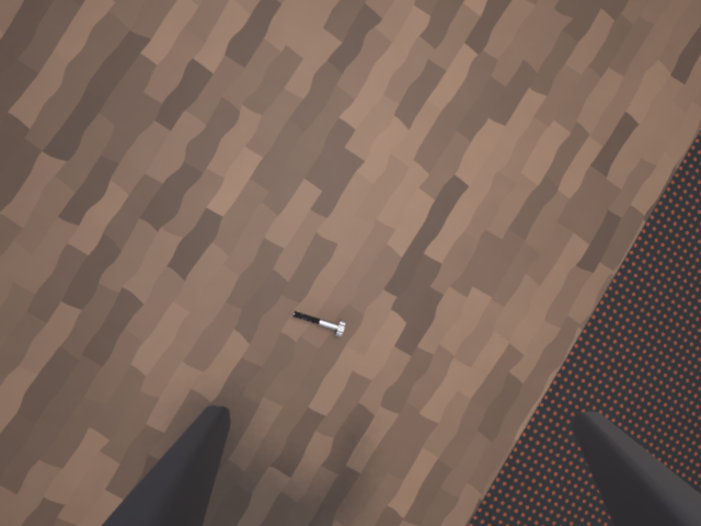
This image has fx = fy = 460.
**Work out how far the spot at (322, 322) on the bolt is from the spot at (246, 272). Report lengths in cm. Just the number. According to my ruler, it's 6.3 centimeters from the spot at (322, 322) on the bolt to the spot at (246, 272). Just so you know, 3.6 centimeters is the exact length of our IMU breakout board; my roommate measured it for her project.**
6.3

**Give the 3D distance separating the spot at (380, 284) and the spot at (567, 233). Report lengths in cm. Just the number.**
15.1

